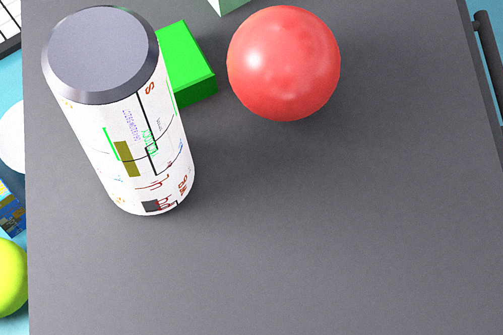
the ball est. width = 6.4cm
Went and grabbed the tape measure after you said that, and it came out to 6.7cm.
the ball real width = 6.7cm
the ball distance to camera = 46.4cm
